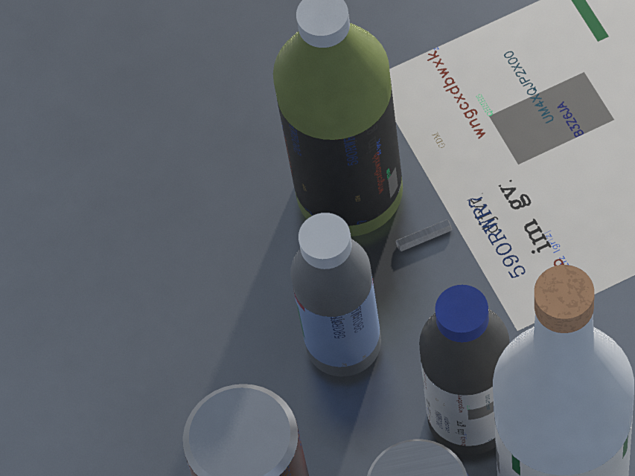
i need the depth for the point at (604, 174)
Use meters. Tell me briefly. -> Roughly 1.6m from the viewpoint.
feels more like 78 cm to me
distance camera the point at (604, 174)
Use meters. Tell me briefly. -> Estimated at 1.6m.
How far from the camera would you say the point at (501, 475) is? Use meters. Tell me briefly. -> The point at (501, 475) sits about 1.42m away.
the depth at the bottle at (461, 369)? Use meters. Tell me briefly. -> Approximately 1.42m.
